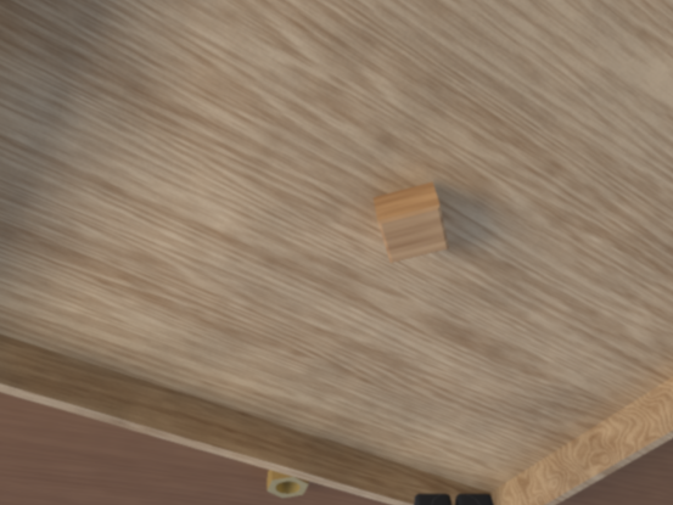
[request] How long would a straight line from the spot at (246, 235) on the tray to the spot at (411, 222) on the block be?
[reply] Close to 5.8 cm.
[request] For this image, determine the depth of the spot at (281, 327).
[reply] It's roughly 24.4 cm from the lens.
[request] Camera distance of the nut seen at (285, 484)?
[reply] I'd estimate 32 cm.
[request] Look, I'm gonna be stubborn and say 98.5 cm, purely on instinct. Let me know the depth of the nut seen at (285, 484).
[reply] About 32 cm.
